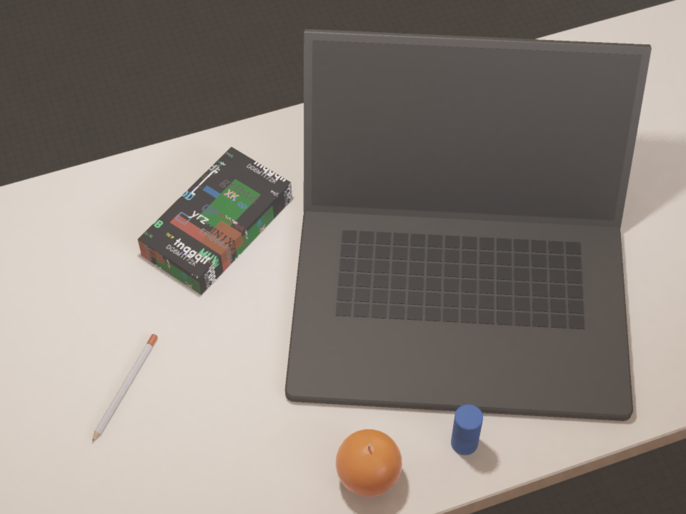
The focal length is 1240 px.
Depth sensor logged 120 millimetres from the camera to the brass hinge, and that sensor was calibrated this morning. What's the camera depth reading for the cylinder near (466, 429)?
1190 millimetres.
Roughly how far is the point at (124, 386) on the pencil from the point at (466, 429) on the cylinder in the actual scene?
356 millimetres.
